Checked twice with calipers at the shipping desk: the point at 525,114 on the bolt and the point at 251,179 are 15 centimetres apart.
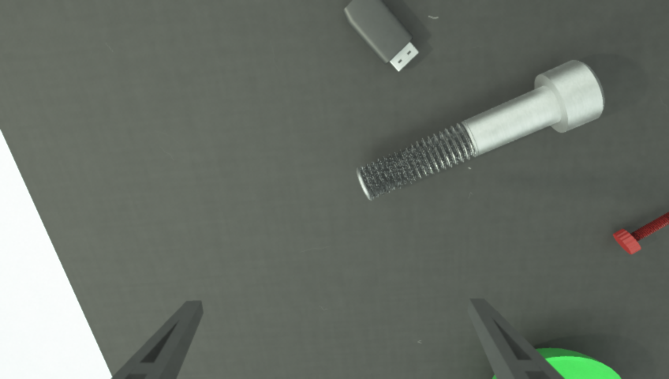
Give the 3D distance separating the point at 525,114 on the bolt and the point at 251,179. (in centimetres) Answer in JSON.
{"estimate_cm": 15}
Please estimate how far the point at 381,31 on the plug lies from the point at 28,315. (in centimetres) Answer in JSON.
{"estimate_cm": 139.5}
